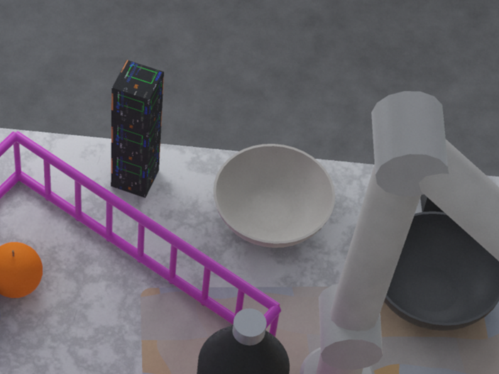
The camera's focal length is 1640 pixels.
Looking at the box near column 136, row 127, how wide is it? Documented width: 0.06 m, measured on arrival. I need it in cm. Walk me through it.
Physical size: about 6.0 cm, as given
There's nothing to calculate: the width is 6.0 cm.
